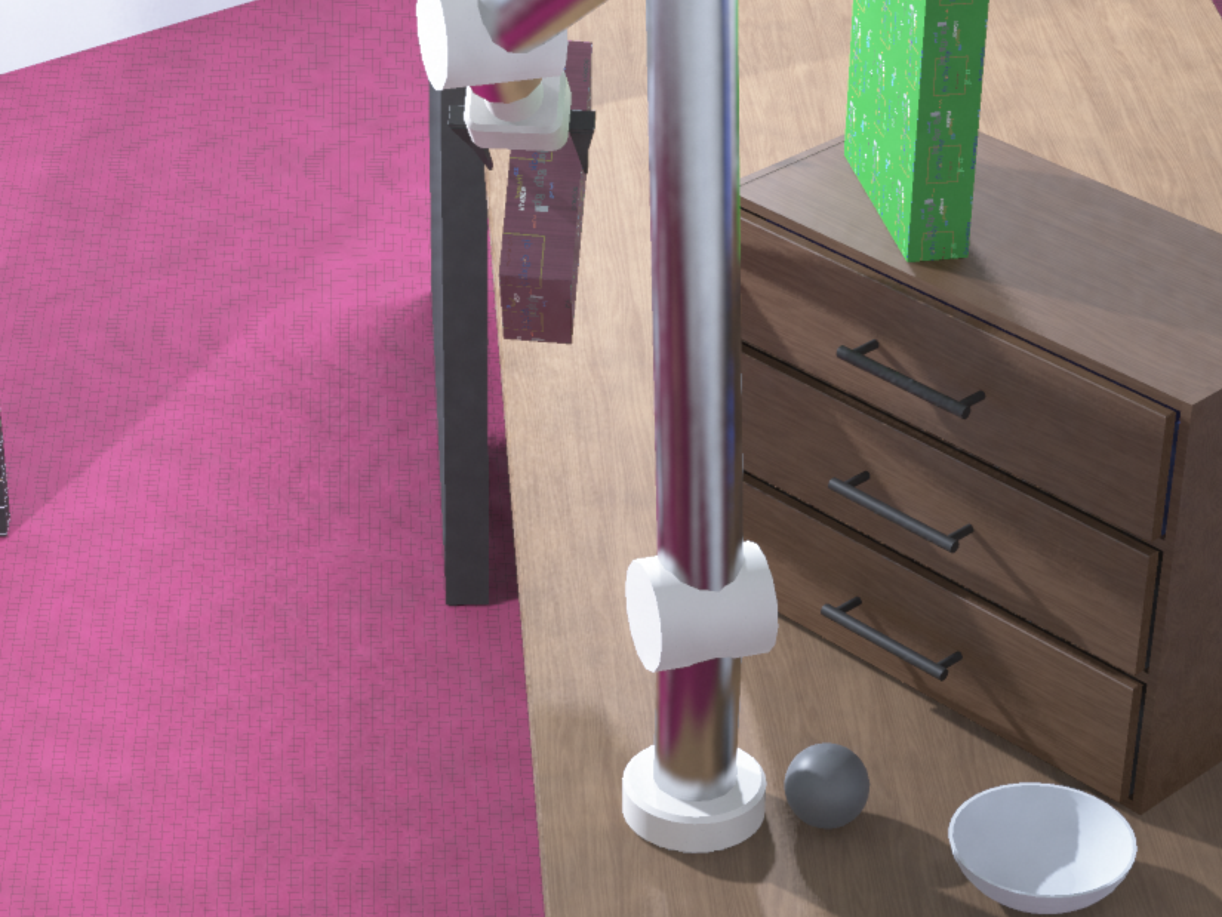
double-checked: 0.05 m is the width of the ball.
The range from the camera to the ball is 1.99 m.
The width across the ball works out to 0.05 m.
